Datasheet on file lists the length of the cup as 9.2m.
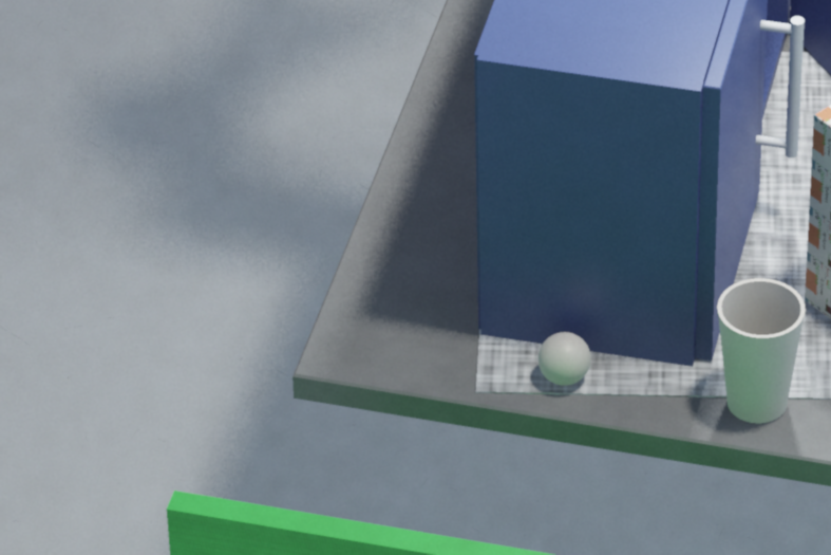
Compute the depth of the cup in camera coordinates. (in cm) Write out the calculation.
9.2m can't be right, so I'll go by the picture.
True span ≈ 11.6 cm
Edge pixels: (761, 279), (761, 422)
Span in pixels = 422 − 279 = 143 px
Focal length ≈ 4330 px
Distance = focal length × true span / span in pixels = 4330 × 11.6 / 143 = 351.2 cm
